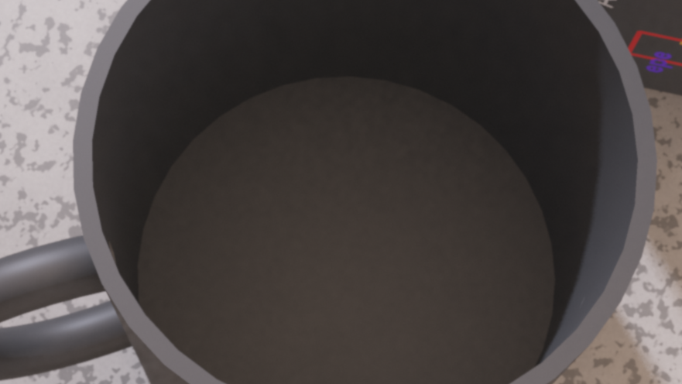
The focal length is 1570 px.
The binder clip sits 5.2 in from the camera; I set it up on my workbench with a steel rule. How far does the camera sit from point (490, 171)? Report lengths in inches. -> Around 12.9 in
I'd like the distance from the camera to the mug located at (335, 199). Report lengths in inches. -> Around 12.8 in
